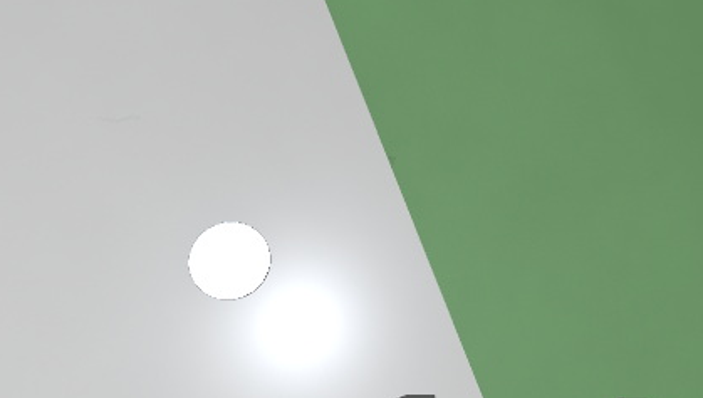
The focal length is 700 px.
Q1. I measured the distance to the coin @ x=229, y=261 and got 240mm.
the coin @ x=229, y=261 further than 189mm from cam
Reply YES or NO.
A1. YES

